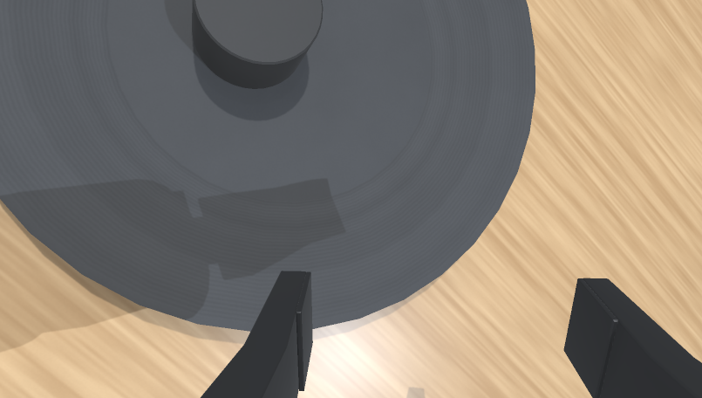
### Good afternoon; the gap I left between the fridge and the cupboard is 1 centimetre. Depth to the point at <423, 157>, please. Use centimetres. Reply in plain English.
About 23.6 centimetres.

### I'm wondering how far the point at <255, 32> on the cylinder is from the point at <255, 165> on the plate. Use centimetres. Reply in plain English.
Roughly 5.8 centimetres.

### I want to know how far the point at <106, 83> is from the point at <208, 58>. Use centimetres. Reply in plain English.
Around 4.3 centimetres, point to point.

